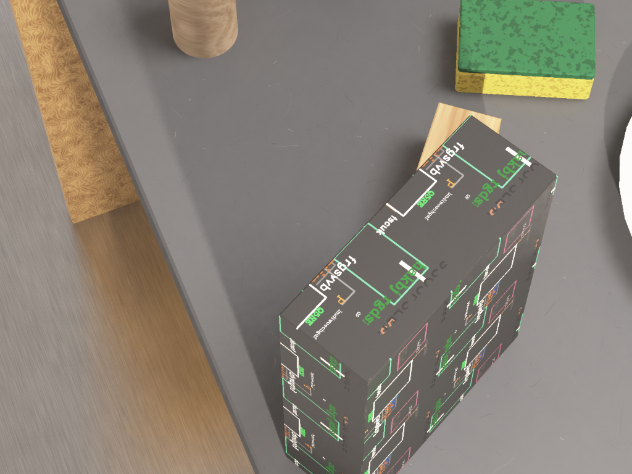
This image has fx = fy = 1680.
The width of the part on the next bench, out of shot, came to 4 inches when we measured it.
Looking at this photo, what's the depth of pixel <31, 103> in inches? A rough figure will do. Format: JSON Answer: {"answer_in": 81}
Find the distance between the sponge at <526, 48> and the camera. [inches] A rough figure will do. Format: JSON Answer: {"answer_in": 44}
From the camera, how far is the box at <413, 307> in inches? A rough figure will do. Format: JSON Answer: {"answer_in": 33}
